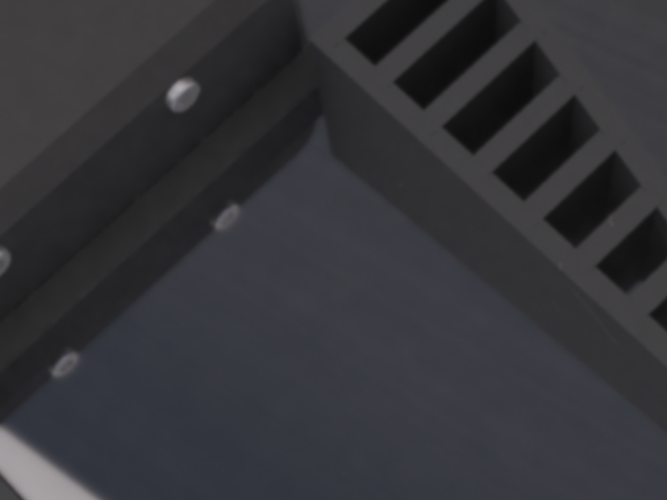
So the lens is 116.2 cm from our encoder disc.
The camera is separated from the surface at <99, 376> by 119.2 cm.
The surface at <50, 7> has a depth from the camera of 21.9 cm.
